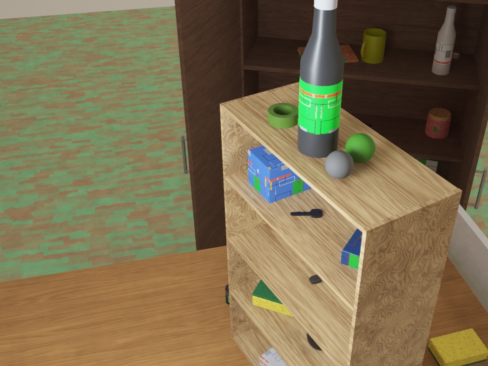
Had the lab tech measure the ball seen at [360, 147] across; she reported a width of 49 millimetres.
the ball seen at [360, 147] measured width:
49 millimetres
